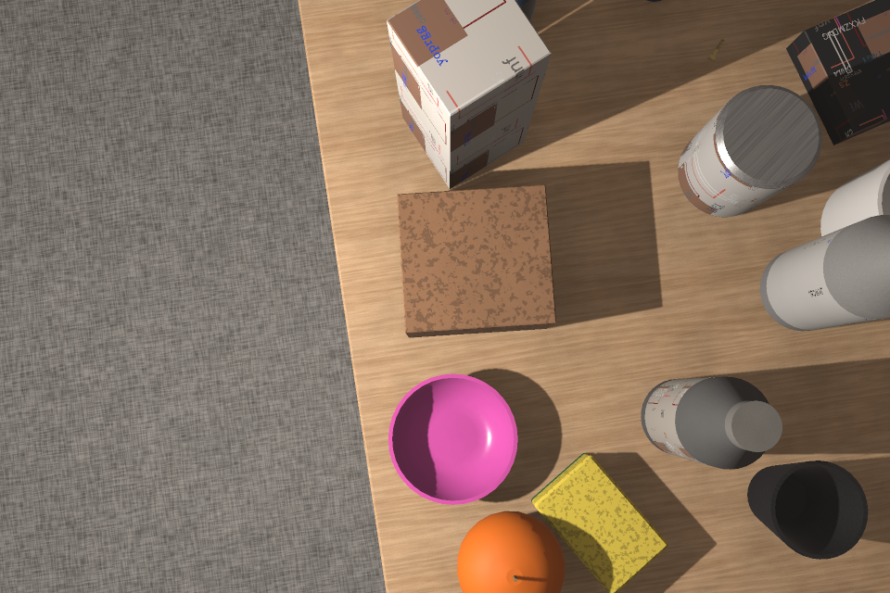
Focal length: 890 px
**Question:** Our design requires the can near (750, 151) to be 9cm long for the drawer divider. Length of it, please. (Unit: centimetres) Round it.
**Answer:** 12cm

